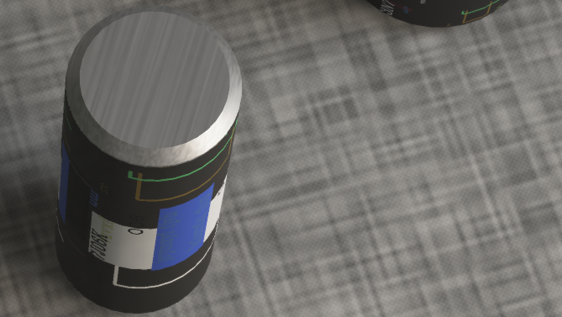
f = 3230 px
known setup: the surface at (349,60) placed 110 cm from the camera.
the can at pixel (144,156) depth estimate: 94 cm
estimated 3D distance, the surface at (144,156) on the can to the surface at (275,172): 15 cm
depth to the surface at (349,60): 110 cm
